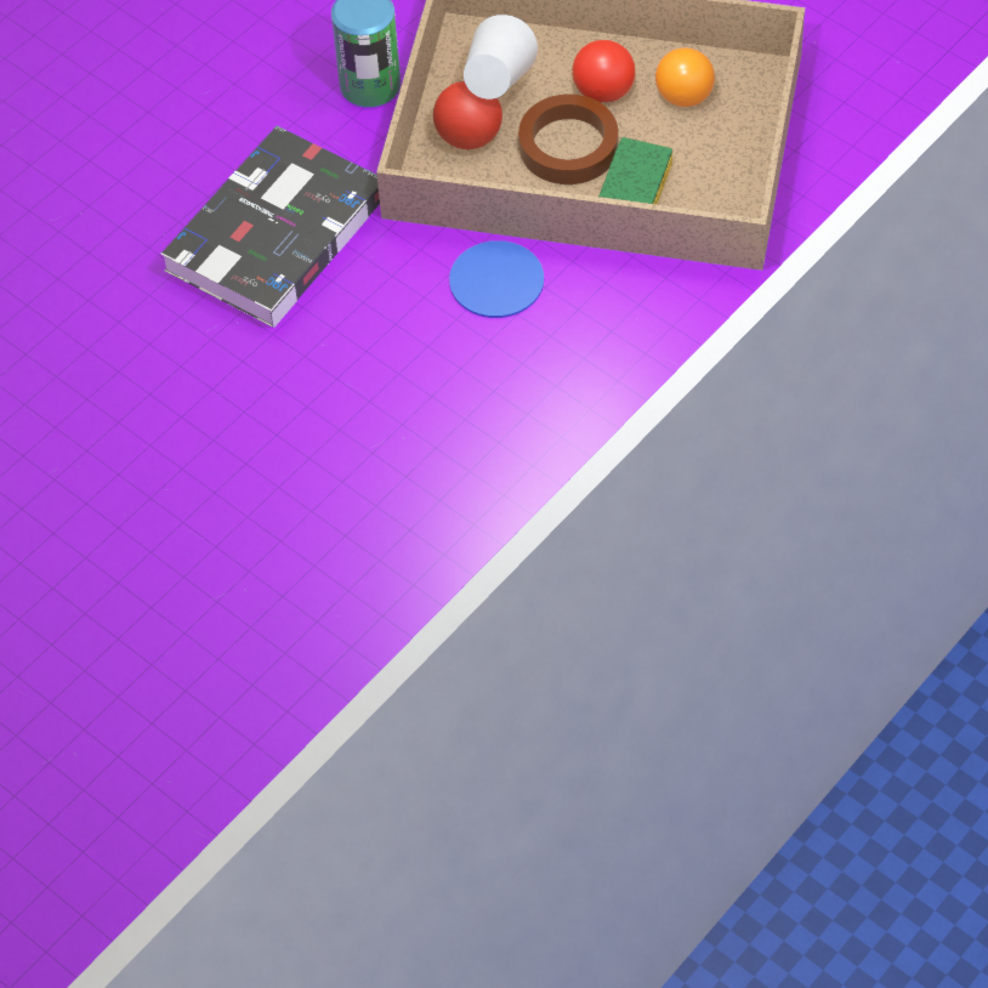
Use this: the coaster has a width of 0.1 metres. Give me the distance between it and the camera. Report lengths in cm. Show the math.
True size ≈ 10.0 cm (from the question)
Endpoints: (449, 279), (543, 279)
Size in the image = 543 - 449 = 94 px
Focal length ≈ 2800 px
Distance from the camera = focal length * true size / size in the image = 2800 * 10.0 / 94 = 297.9 cm
